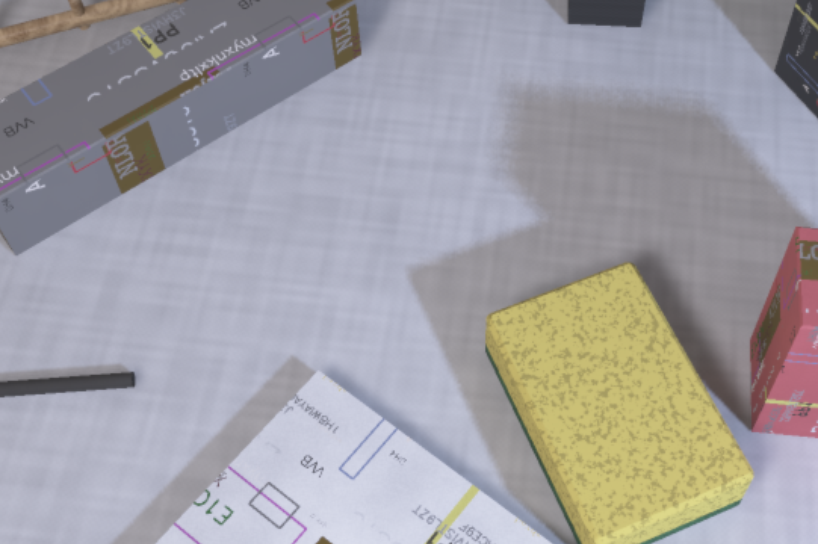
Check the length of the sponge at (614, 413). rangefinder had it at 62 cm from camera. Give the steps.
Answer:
Depth = 62.0 cm (your figure)
Opposite edges: (559, 287), (676, 531)
Size in the image = √((676 - 559)² + (531 - 287)²) = 271 px
Focal length ≈ 1250 px
Physical size = depth × size in the image / focal length = 62.0 × 271 / 1250 = 13.4 cm
